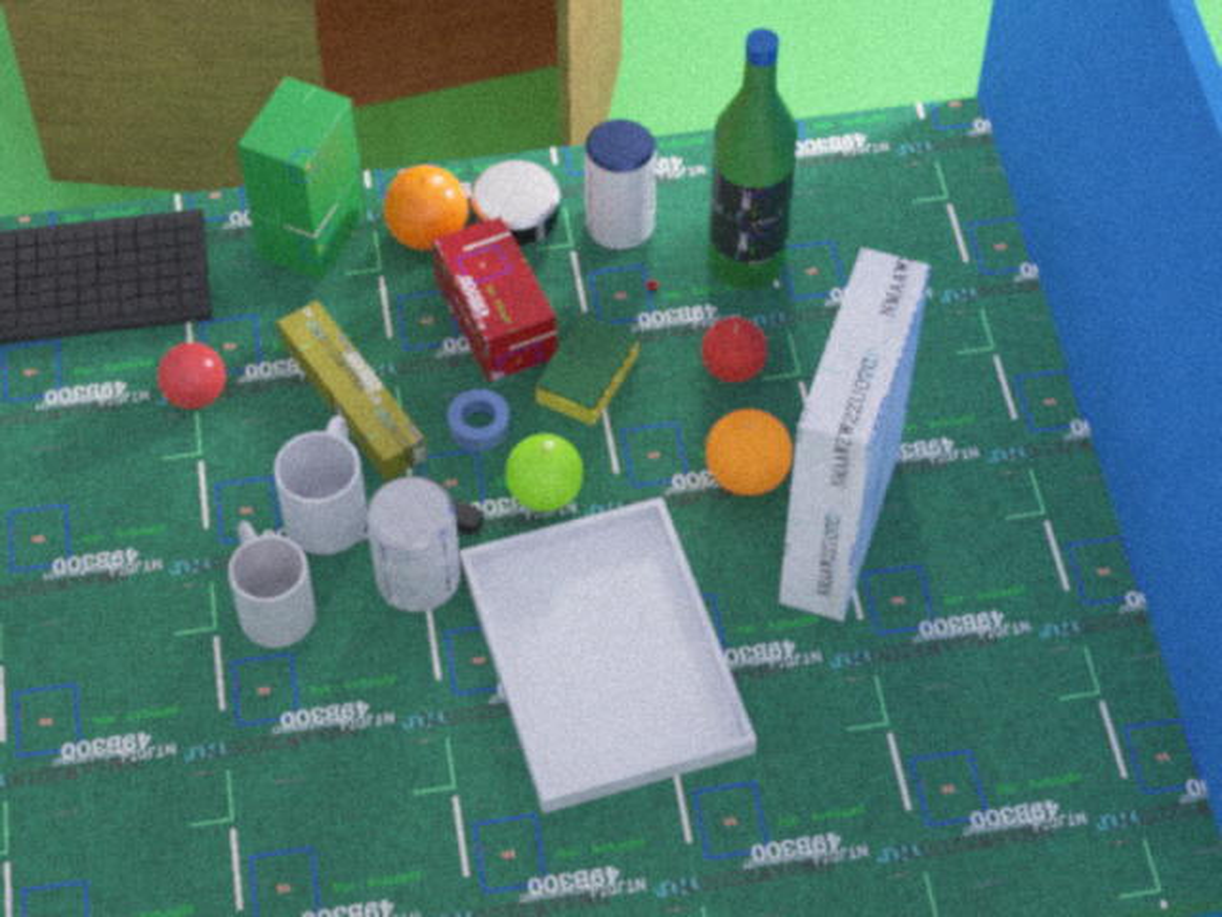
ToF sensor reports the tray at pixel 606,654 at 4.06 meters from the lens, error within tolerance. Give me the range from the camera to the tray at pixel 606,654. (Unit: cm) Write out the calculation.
Distance from the camera ≈ 406.0 cm (as stated)
Answer: 406.0 cm
